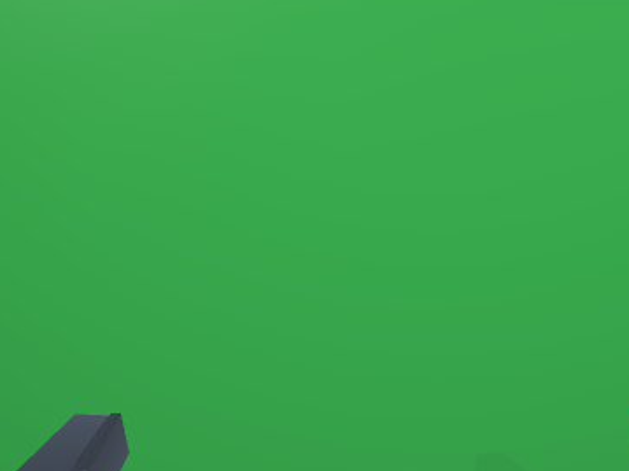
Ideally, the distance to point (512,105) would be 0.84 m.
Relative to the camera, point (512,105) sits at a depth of 0.173 m.
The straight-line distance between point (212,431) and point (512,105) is 0.133 m.
